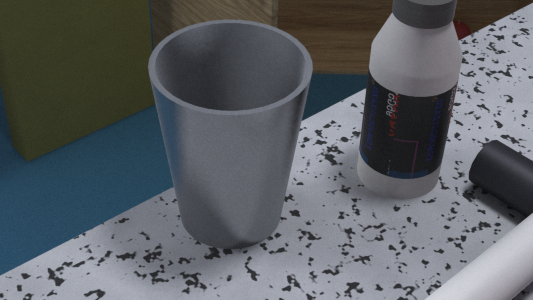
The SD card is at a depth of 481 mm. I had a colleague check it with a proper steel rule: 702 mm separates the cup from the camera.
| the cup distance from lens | 702 mm. |
